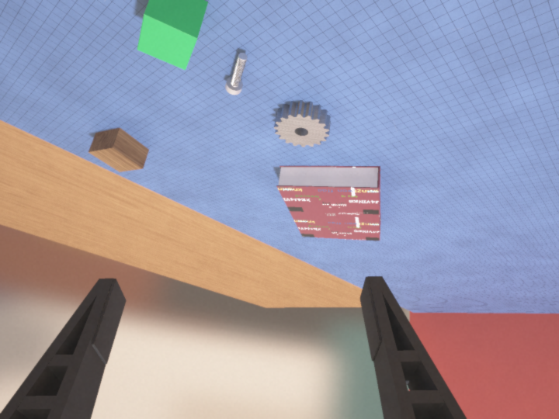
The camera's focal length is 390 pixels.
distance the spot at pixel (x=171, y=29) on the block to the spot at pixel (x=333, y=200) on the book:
11.6 inches
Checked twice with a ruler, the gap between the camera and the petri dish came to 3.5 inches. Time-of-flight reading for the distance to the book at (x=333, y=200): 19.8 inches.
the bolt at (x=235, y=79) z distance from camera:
13.6 inches
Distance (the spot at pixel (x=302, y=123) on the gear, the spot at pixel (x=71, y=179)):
104.9 inches
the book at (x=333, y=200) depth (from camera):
19.8 inches
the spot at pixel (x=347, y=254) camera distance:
31.2 inches
